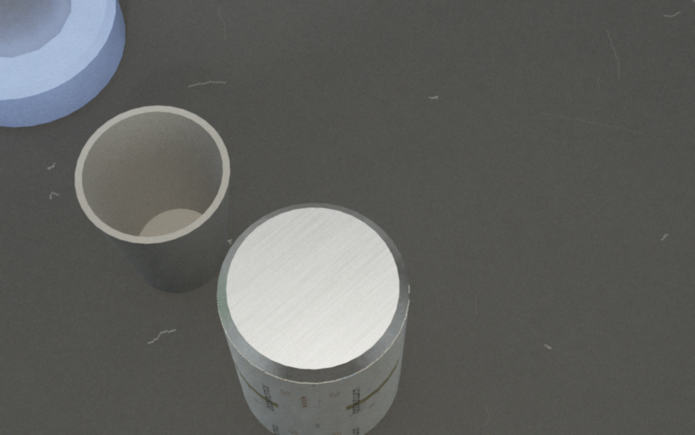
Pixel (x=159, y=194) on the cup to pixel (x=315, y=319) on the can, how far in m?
The distance is about 0.155 m.
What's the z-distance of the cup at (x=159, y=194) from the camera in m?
Maybe 0.55 m.
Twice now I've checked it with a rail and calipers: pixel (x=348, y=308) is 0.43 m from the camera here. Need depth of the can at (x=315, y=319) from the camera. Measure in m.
0.428 m from the camera.
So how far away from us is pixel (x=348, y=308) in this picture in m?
According to the information above, 0.43 m.
